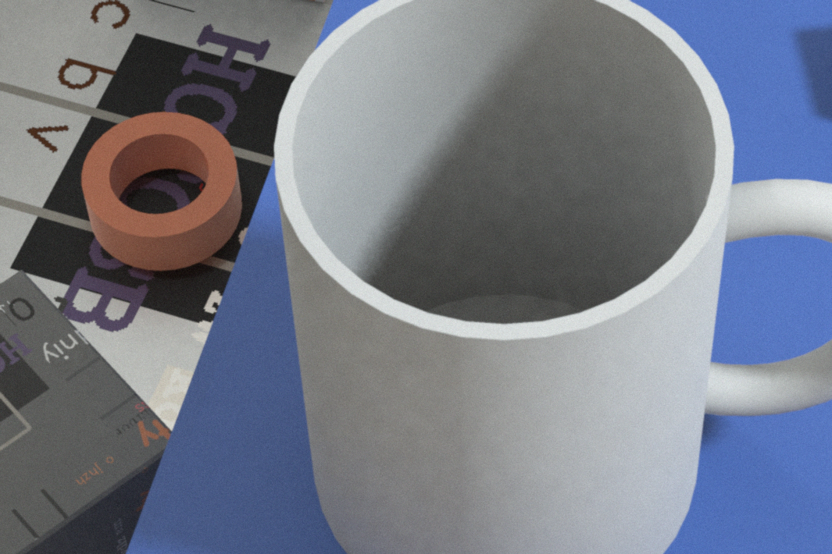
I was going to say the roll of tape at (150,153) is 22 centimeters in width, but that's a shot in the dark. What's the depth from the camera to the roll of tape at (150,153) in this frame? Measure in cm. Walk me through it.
Actual size: about 4.9 cm
Opposite edges: (86, 208), (237, 174)
Size in pixels = sqrt((237 - 86)^2 + (208 - 174)^2) = 155 px
Focal length: about 2620 px
Depth = focal length * actual size / size in pixels = 2620 * 4.9 / 155 = 82.8 cm
